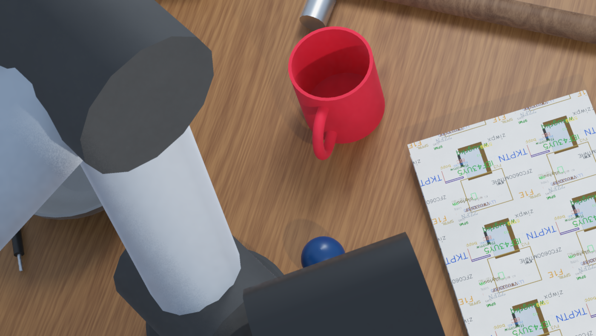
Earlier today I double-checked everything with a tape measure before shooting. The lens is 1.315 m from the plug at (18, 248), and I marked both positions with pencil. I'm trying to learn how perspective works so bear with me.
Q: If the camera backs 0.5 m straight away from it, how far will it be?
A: 1.815 m
